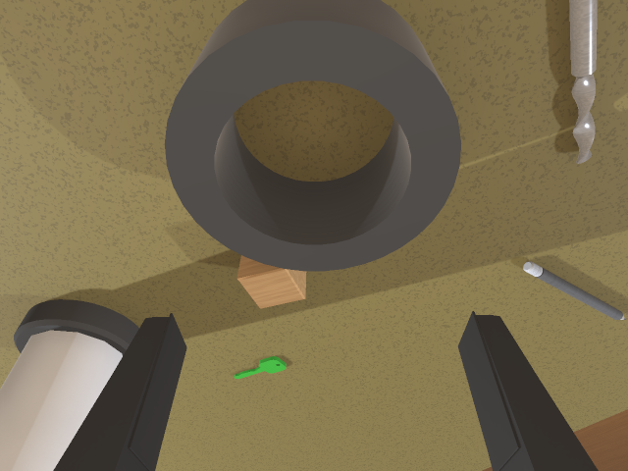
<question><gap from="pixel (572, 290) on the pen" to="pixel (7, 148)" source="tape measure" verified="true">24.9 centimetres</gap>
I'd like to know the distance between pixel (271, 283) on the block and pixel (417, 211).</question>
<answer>About 7.1 centimetres</answer>
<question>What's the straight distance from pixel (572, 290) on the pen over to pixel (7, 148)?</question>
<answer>24.9 centimetres</answer>
